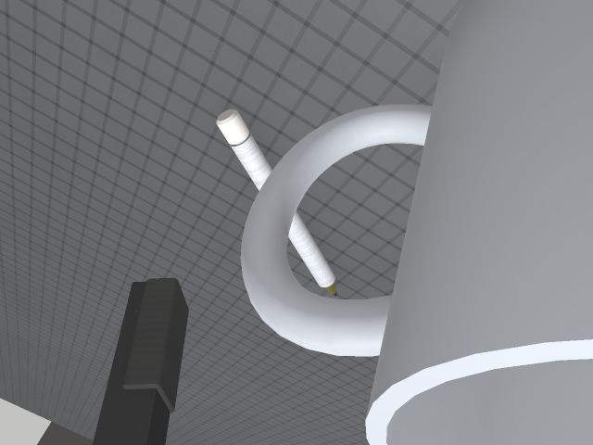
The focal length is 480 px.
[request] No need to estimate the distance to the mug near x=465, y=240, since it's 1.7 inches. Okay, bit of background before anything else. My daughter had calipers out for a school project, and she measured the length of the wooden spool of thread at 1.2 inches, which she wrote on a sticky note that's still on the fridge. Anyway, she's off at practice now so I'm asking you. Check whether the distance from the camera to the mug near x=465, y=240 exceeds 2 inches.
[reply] No
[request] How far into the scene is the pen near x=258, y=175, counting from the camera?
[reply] 5.2 inches
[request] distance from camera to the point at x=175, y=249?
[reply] 7.3 inches
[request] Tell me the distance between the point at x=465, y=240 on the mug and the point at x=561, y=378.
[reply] 2 inches
